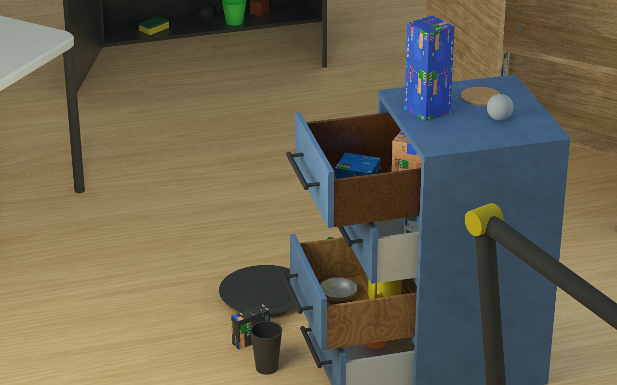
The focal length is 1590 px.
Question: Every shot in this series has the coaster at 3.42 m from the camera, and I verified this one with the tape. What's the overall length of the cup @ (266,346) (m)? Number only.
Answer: 0.12

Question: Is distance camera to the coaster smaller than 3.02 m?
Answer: no

